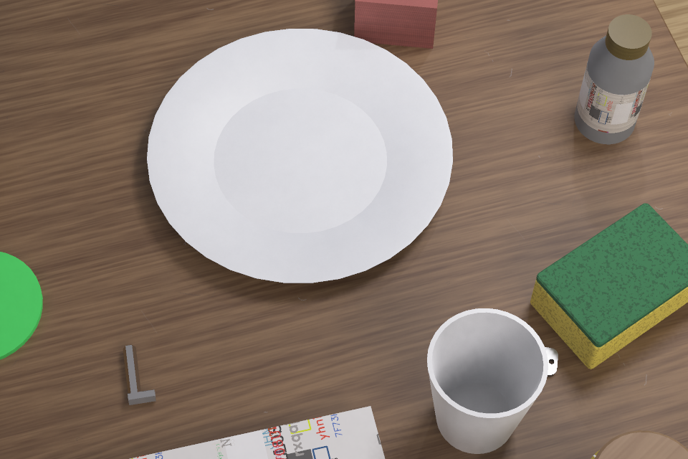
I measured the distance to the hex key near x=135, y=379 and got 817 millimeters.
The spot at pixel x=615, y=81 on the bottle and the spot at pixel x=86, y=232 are 327 millimeters apart.
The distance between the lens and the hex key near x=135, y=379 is 817 millimeters.
